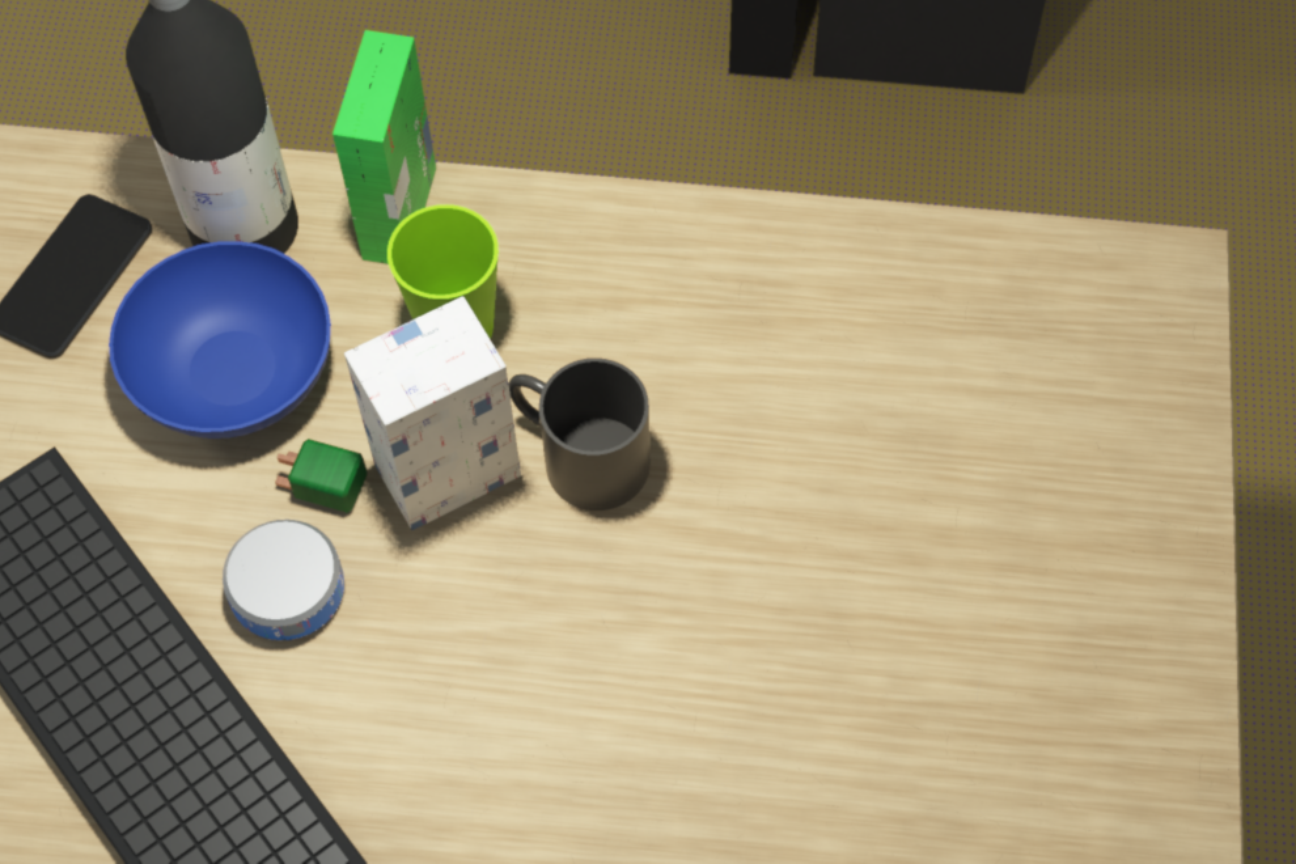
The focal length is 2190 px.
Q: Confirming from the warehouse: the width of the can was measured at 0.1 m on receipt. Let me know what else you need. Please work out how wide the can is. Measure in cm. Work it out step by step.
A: Actual size ~ 10.0 cm, as given
Answer: 10.0 cm
